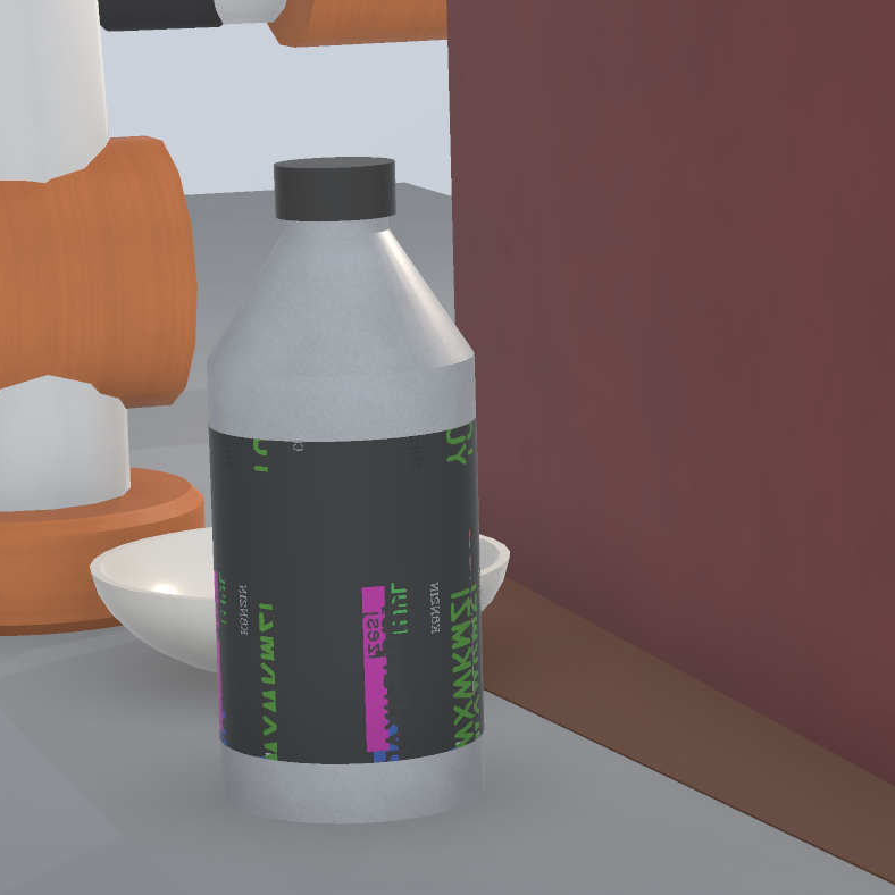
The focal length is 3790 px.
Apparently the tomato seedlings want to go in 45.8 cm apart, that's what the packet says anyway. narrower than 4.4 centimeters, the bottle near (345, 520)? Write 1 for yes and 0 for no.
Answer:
0
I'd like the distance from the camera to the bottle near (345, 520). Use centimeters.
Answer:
Close to 91.3 centimeters.
